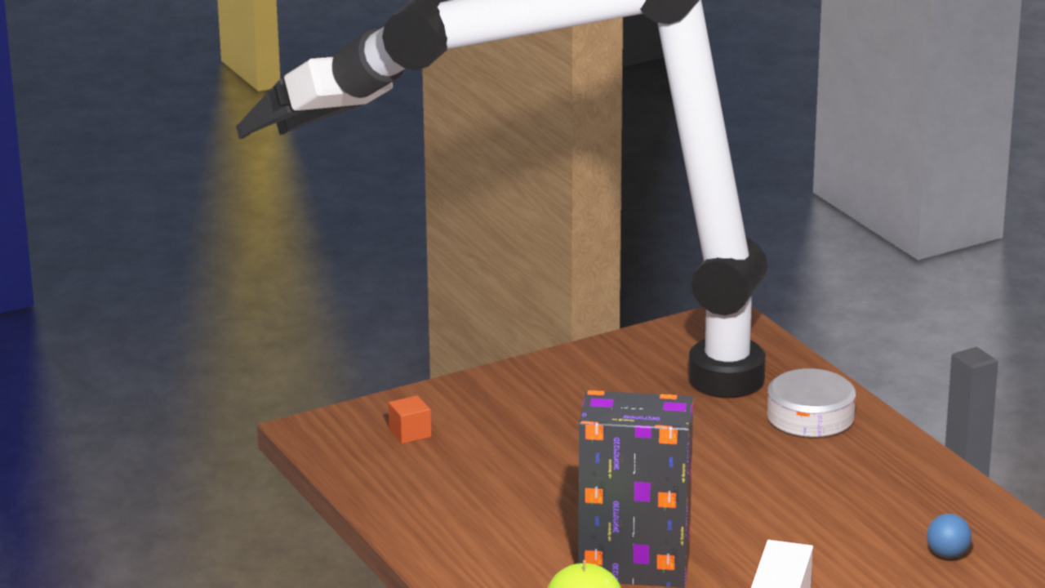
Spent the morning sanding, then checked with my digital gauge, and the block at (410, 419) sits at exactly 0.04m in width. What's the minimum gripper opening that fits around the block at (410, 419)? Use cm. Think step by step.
Real size ~ 4.0 cm (your figure)
Answer: 4.0 cm
